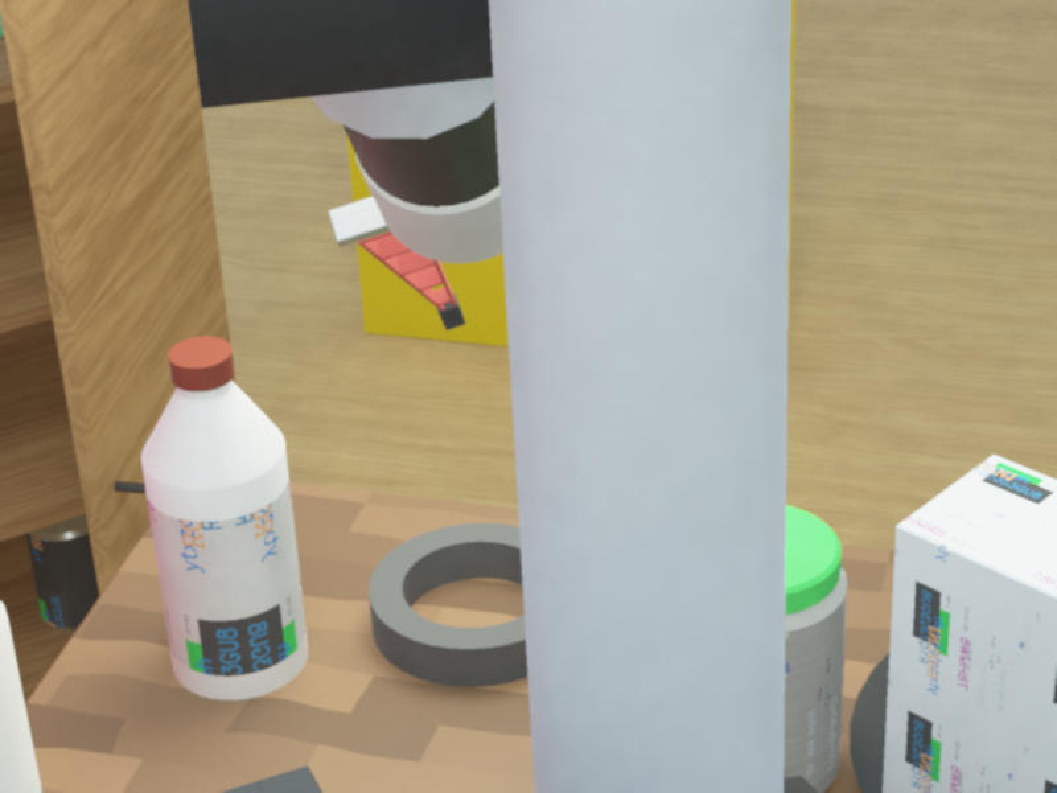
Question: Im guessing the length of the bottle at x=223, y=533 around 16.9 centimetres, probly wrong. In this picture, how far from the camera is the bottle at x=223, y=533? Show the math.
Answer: Actual span ≈ 18.9 cm
Opposite edges: (198, 337), (244, 699)
Span in pixels = √((244 - 198)² + (699 - 337)²) = 365 px
Focal length ≈ 2280 px
Depth = focal length × actual span / span in pixels = 2280 × 18.9 / 365 = 118.1 cm
